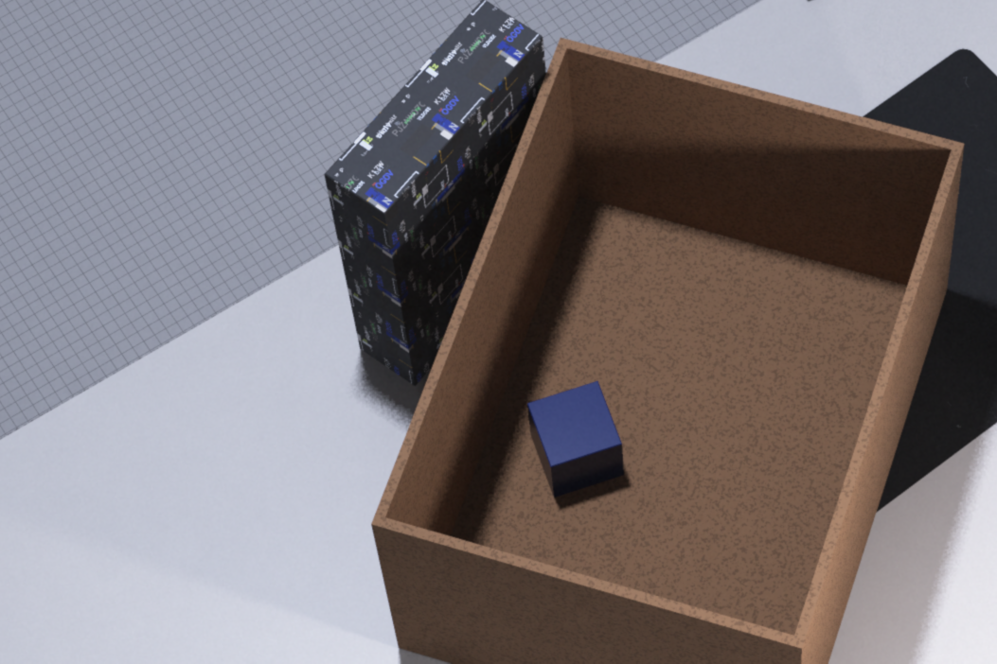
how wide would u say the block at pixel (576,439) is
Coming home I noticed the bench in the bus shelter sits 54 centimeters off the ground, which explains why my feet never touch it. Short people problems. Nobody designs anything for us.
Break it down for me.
Distance from the camera ≈ 254.8 cm
Endpoints: (537, 451), (614, 426)
Size in the image = √((614 - 537)² + (451 - 426)²) = 81 px
Focal length ≈ 3510 px
True size = distance from the camera × size in the image / focal length = 254.8 × 81 / 3510 = 5.9 cm
